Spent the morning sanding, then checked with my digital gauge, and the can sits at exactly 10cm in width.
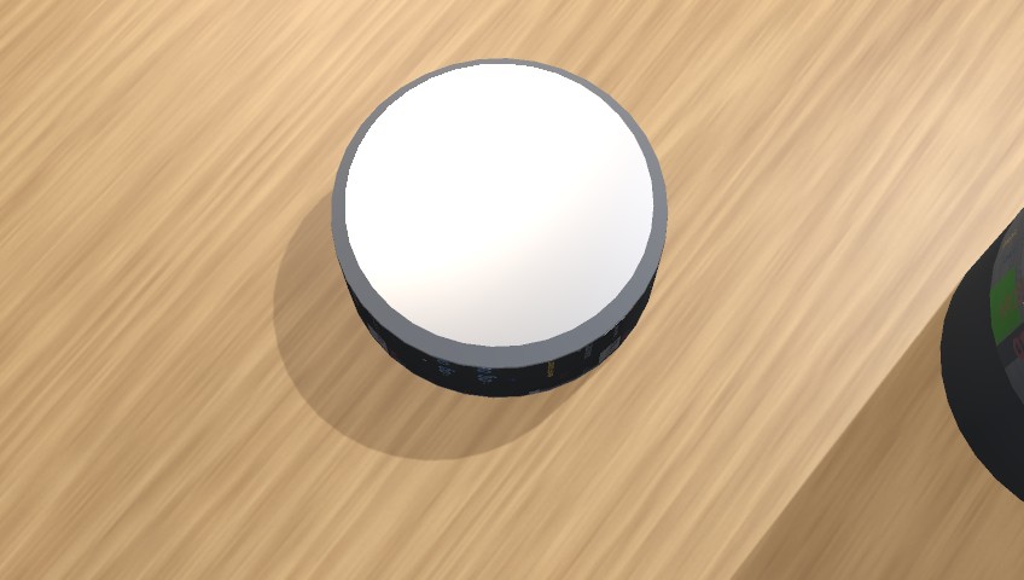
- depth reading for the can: 39cm.
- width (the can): 10cm.
